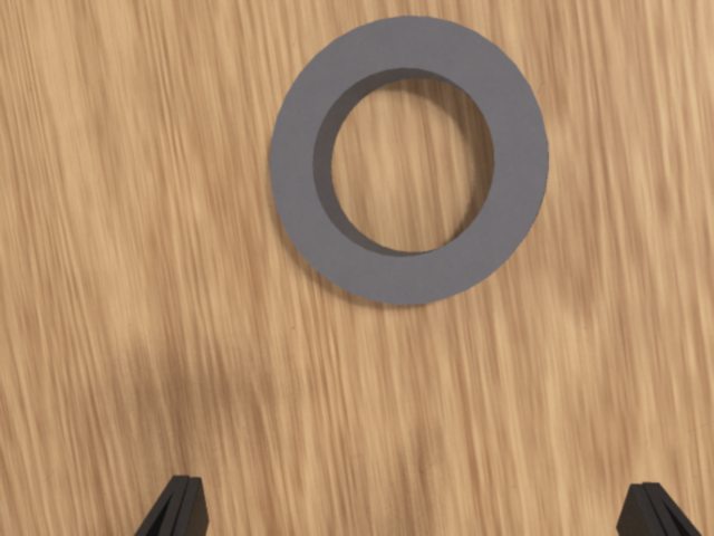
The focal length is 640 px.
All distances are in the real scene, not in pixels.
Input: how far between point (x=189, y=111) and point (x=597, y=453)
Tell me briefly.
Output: I'd say 0.245 meters.
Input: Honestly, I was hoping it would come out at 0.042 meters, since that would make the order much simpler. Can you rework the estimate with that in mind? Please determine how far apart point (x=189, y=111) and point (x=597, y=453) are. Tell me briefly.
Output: Around 0.245 meters, point to point.
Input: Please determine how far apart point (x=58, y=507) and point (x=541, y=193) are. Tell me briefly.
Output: Estimated: 0.316 meters.
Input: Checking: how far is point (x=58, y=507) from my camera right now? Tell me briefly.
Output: Estimated at 0.365 meters.
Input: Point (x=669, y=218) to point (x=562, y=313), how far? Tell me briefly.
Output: It's about 0.056 meters.
